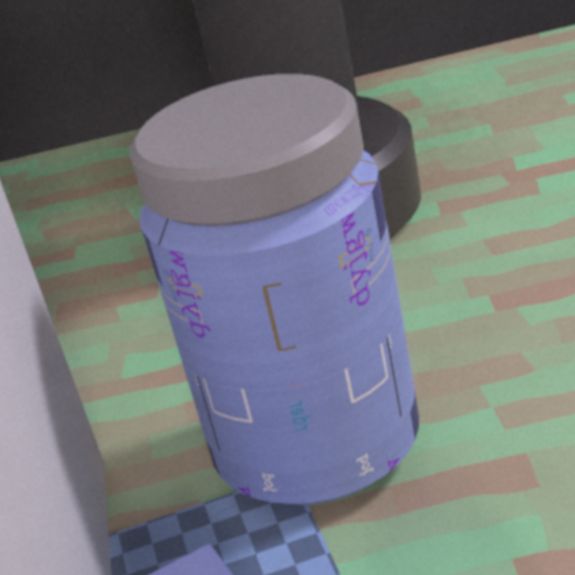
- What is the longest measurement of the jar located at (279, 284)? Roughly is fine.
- ~11 cm
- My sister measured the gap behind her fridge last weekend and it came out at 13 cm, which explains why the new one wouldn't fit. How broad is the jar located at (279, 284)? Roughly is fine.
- ~6 cm
